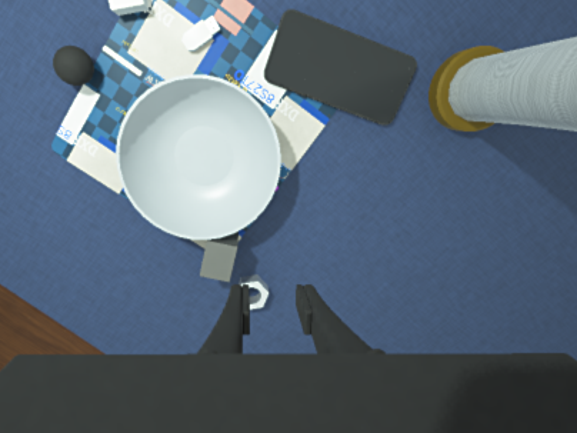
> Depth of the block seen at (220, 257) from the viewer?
~40 centimetres
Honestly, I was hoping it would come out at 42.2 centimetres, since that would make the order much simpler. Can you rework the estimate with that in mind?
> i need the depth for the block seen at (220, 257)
~40 centimetres
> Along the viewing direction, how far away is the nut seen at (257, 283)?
~45.6 centimetres
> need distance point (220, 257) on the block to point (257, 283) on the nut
~7.8 centimetres
